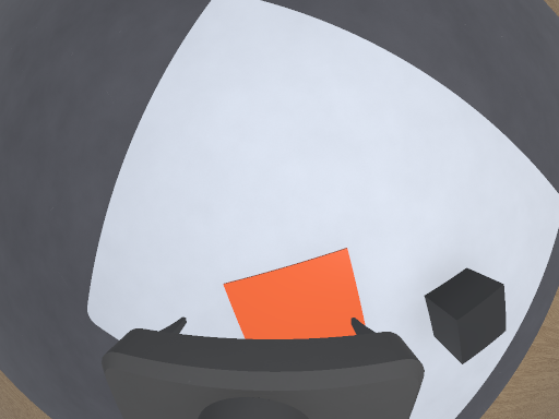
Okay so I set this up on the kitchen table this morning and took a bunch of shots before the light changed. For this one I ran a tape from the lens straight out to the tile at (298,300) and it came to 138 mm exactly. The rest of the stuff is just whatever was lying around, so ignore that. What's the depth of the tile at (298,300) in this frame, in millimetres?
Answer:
138 mm
